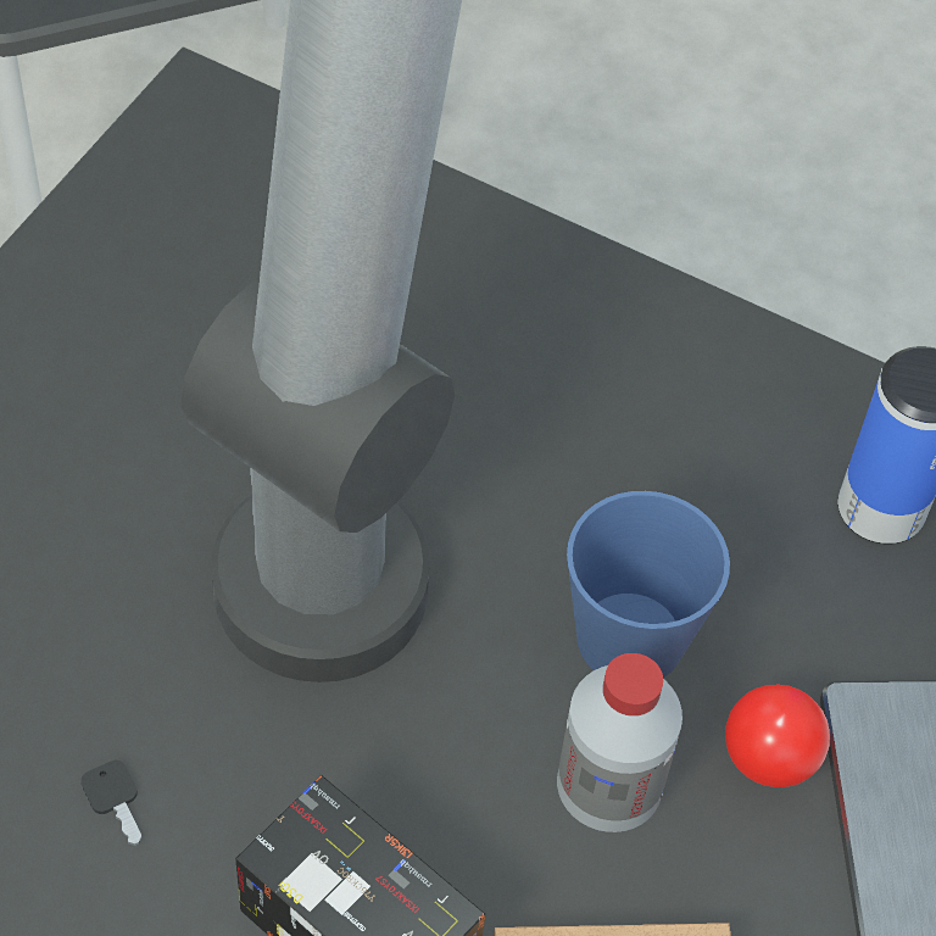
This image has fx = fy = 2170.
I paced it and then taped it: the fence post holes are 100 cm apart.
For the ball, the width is 6 cm.
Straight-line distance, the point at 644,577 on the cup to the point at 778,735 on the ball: 14 cm.
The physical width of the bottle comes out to 6 cm.
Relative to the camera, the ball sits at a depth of 118 cm.
